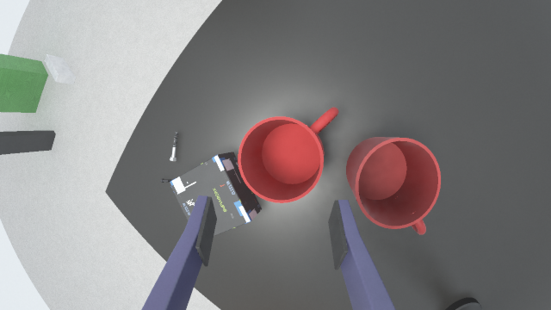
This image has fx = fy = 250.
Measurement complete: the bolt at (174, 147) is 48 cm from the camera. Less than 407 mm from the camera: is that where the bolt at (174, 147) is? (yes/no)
No
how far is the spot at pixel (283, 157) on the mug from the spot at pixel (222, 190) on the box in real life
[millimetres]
124 mm
